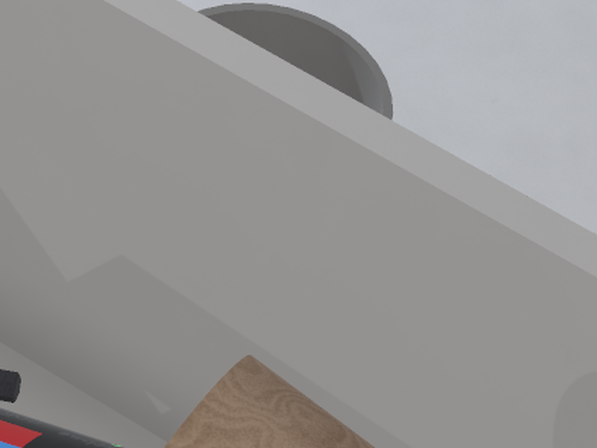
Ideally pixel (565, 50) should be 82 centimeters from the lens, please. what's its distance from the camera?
119.1 centimeters
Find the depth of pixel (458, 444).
97.8 centimeters
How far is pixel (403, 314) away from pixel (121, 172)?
9.4 centimeters
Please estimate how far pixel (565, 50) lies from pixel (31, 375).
23.7 centimeters
